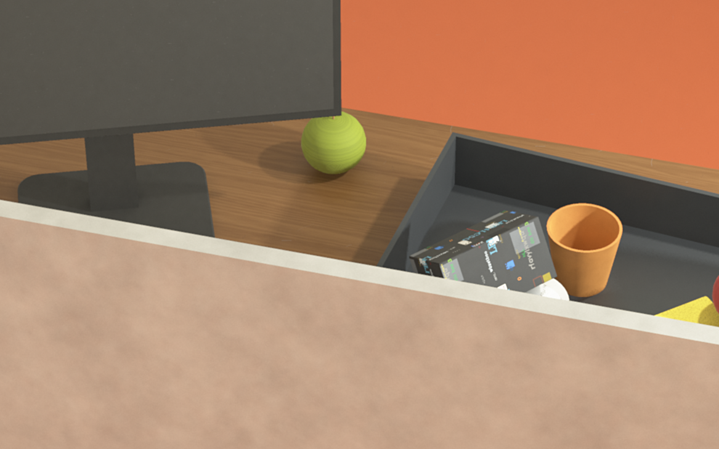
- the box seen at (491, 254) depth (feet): 9
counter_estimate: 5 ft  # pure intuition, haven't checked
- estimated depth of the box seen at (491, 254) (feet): 9
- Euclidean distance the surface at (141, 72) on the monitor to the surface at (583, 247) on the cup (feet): 2
